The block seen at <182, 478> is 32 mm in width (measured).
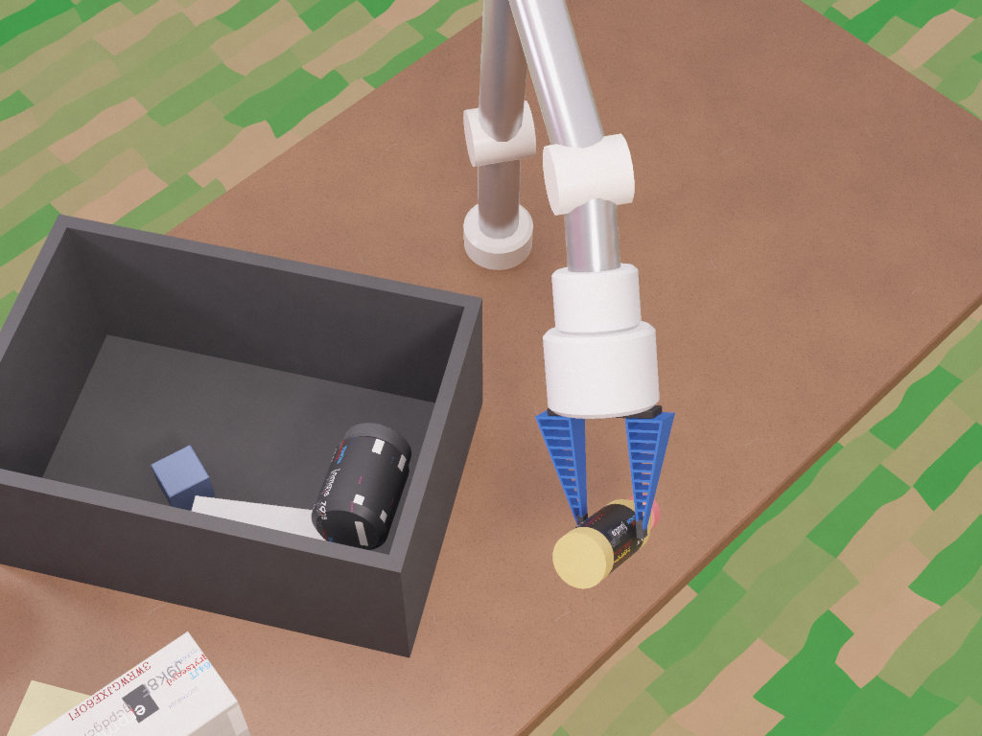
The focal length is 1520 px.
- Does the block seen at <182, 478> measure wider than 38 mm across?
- No.
